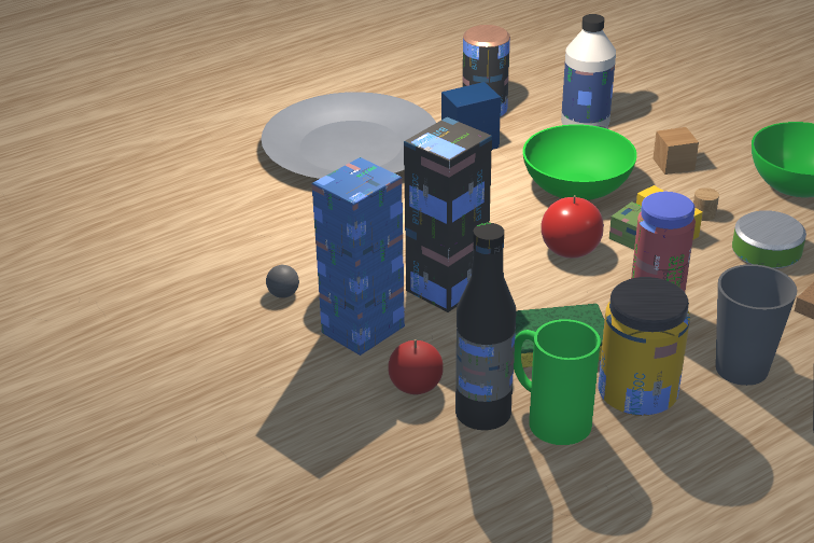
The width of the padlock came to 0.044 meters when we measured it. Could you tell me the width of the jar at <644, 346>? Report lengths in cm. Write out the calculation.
Depth ~ 137.6 cm
Opposite edges: (603, 340), (684, 351)
Size in pixels = sqrt((684 - 603)**2 + (351 - 340)**2) = 82 px
Focal length ~ 1330 px
Actual size = depth * size in pixels / focal length = 137.6 * 82 / 1330 = 8.5 cm
